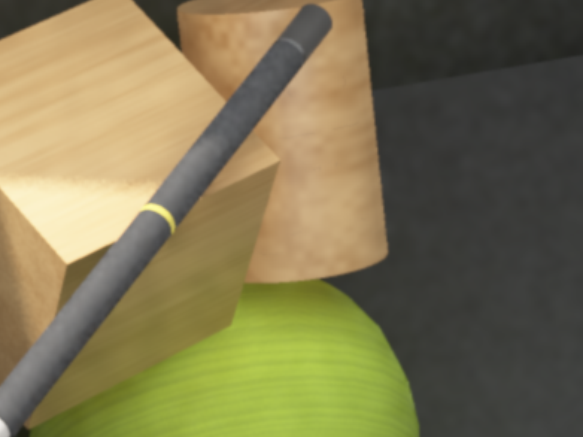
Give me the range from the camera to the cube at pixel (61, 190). ~650 millimeters
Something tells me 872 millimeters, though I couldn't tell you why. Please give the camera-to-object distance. ~650 millimeters
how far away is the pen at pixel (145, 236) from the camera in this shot ~633 millimeters
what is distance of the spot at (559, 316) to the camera ~796 millimeters
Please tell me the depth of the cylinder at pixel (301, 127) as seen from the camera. ~692 millimeters
